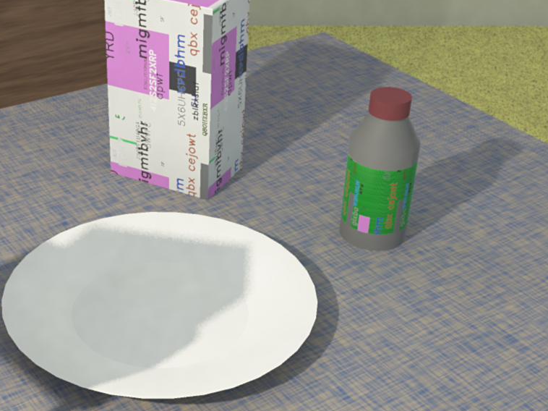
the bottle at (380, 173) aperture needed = 5 centimetres
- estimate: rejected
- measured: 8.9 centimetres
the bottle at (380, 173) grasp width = 8.9 centimetres
